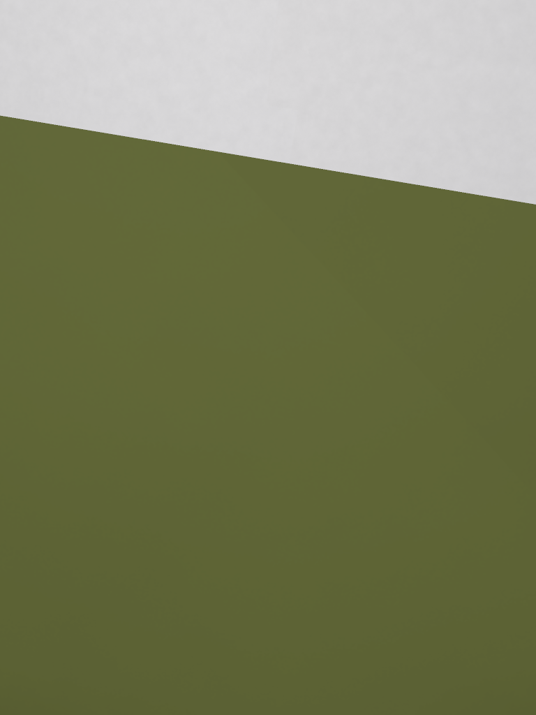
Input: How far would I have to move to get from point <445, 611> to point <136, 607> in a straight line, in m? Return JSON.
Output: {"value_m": 0.072}
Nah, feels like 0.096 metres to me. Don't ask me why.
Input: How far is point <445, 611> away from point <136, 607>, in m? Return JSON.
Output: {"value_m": 0.072}
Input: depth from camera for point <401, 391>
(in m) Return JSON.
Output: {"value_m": 0.152}
